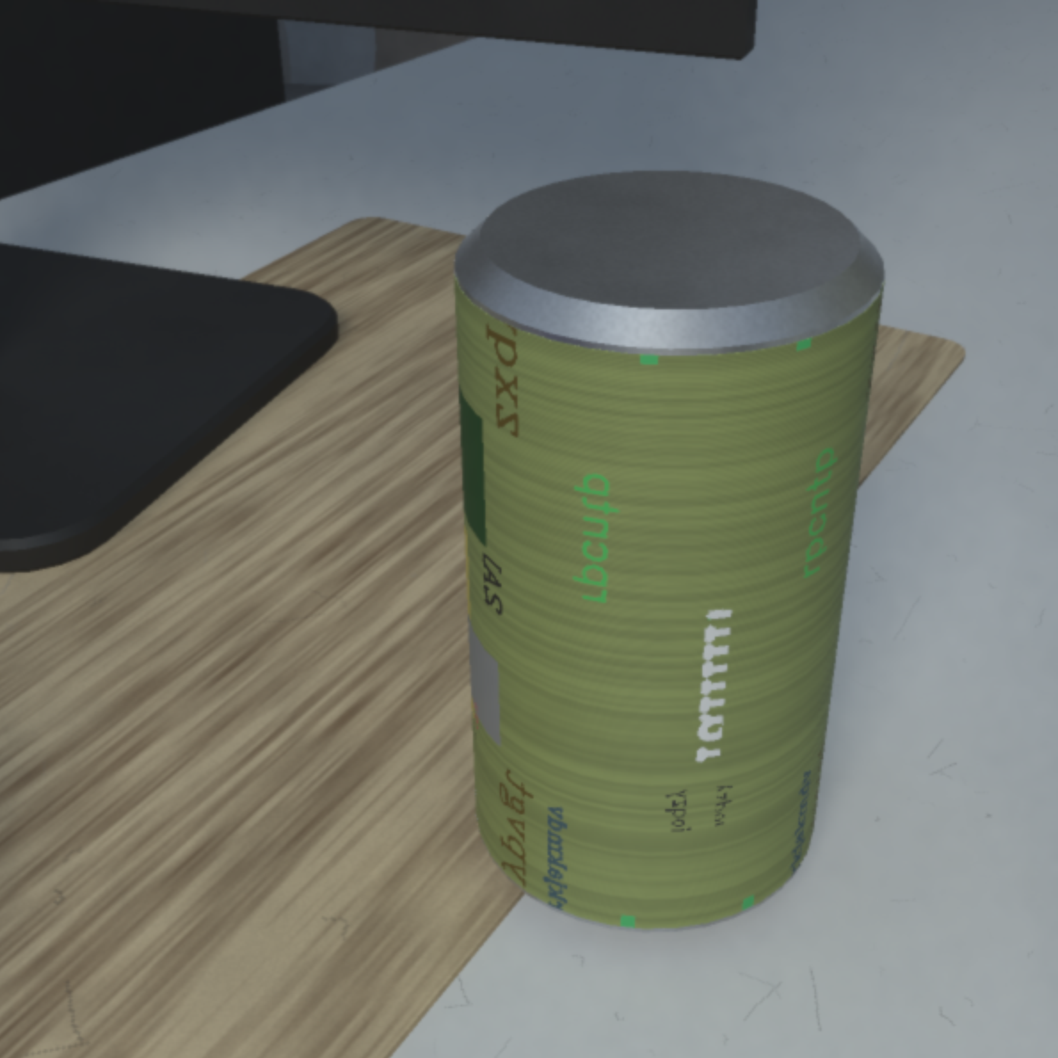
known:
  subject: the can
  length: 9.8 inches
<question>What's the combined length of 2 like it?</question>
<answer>19.6 inches</answer>
